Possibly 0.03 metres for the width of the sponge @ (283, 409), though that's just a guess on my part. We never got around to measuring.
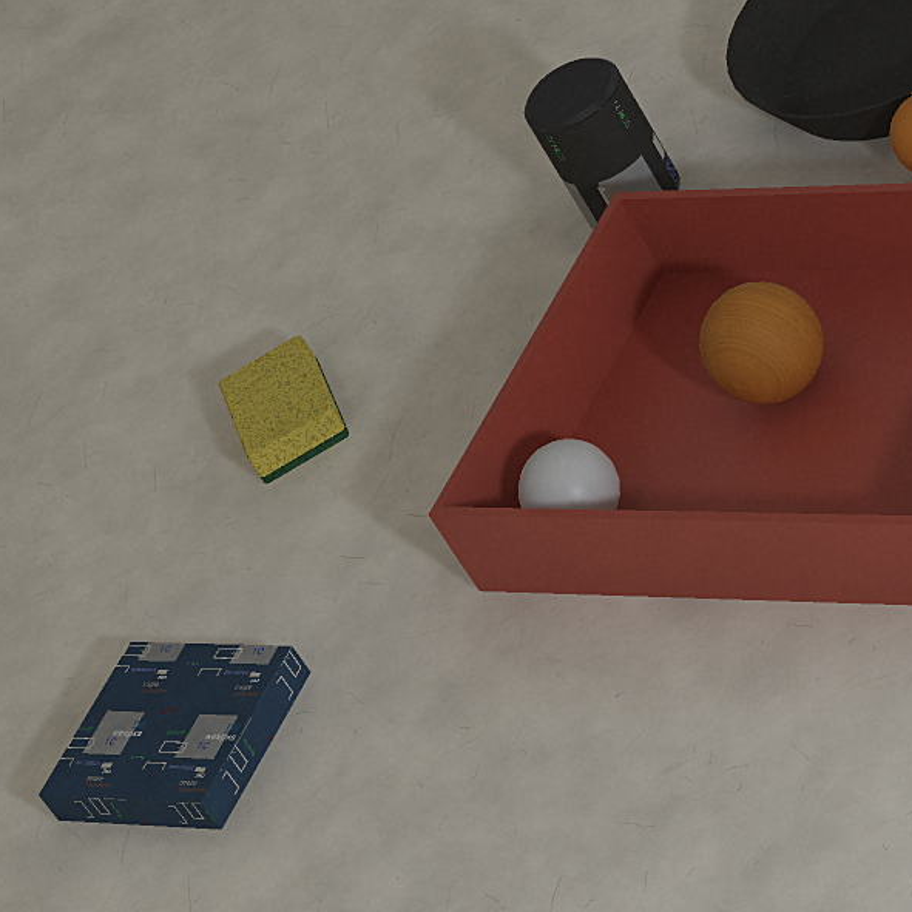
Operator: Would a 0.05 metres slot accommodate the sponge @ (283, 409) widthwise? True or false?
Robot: False
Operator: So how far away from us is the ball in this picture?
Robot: Estimated at 2.83 metres.
